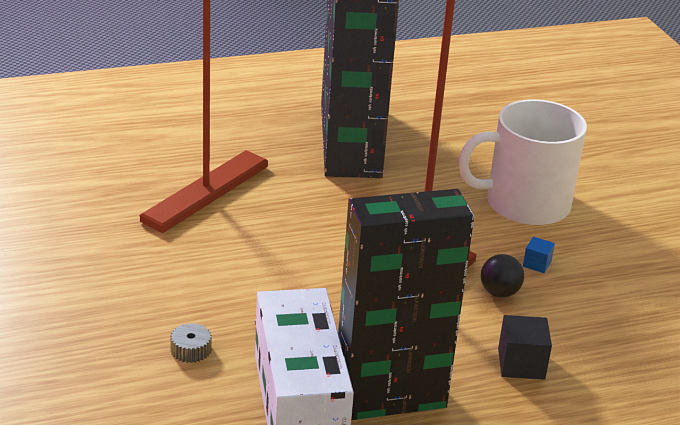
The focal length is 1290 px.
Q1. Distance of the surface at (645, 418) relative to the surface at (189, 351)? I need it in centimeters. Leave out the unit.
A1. 38.1

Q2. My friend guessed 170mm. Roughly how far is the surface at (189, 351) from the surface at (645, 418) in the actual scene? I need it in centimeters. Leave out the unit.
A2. 38.1

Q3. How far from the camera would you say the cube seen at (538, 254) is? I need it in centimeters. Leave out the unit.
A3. 121.2

